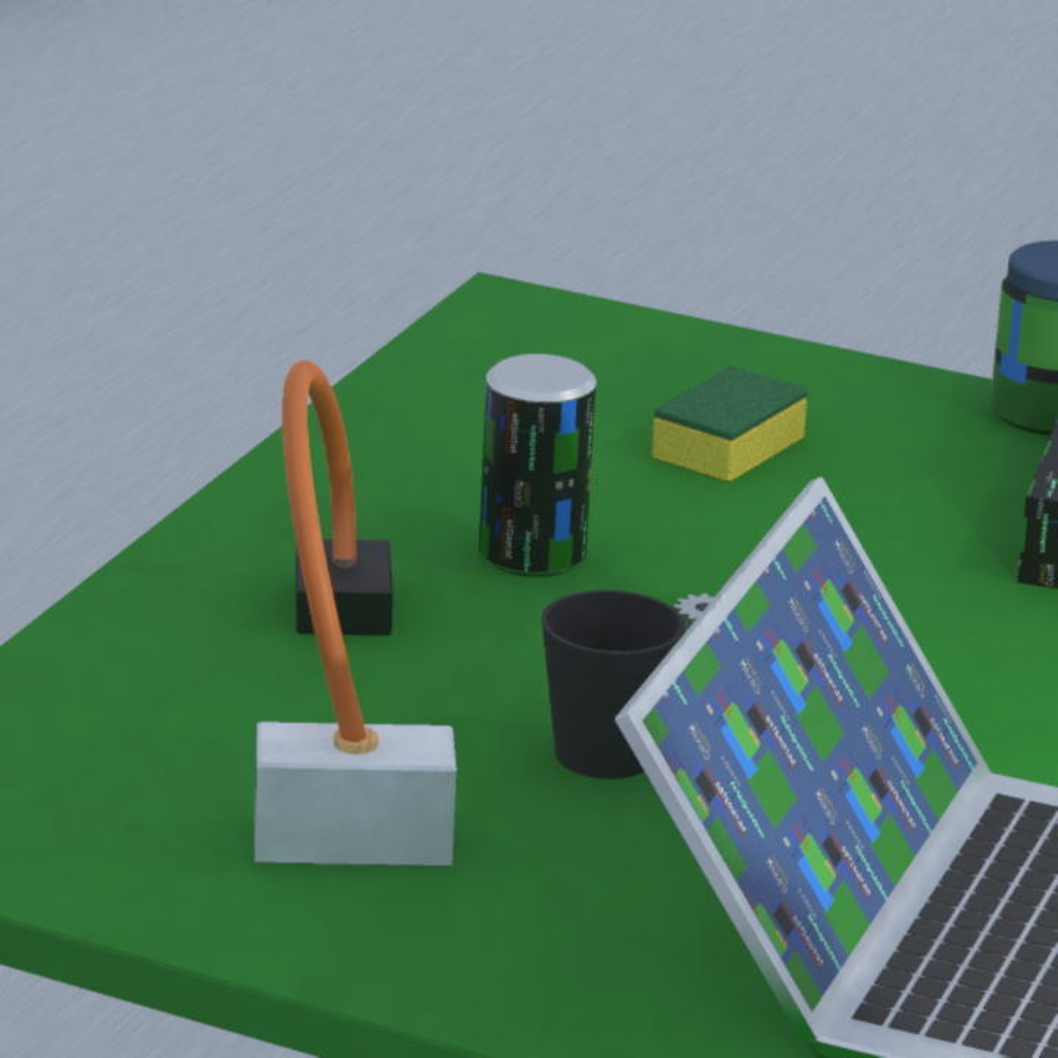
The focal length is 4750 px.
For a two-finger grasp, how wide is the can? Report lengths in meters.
0.07 meters wide.
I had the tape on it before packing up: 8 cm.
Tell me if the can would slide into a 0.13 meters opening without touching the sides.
yes
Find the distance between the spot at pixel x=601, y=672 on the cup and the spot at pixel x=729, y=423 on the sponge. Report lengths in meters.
It comes to 0.53 meters.
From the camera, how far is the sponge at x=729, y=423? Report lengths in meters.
The camera is 3.68 meters from the sponge at x=729, y=423.
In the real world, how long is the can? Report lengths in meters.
It's 0.16 meters long.
